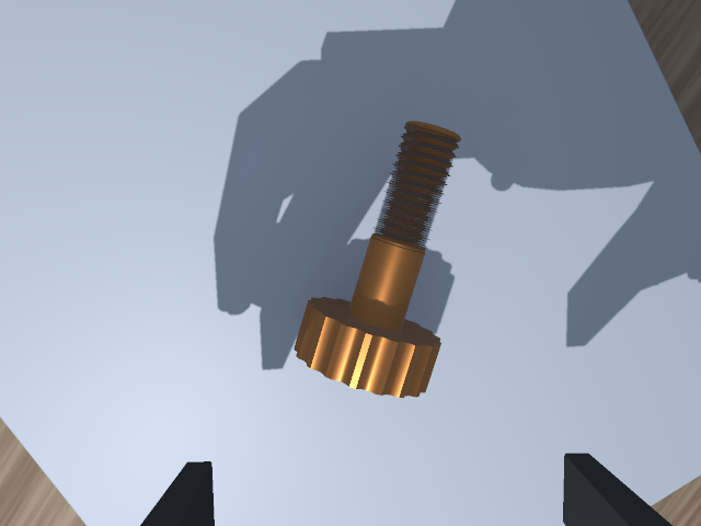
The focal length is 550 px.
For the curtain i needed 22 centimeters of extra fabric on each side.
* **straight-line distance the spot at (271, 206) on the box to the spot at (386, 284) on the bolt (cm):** 4
